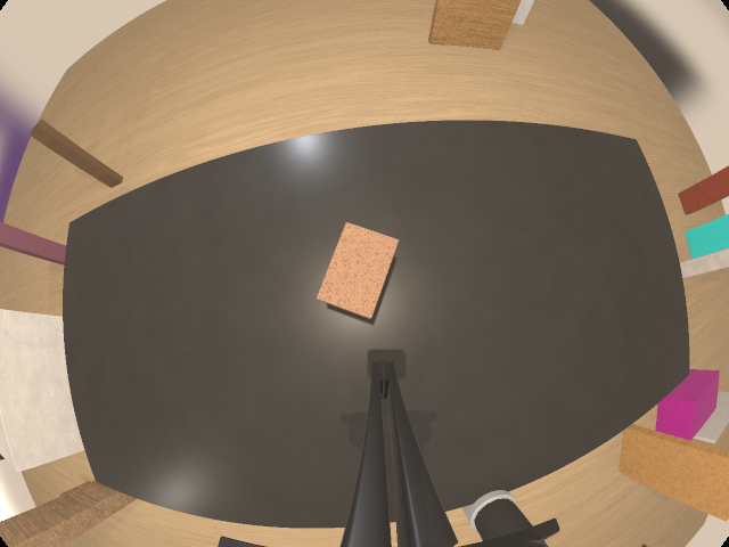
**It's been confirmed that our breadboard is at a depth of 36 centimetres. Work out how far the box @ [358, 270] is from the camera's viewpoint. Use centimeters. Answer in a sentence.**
It's about 32.9 centimetres away.

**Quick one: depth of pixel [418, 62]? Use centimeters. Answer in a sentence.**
That's 134.9 centimetres.

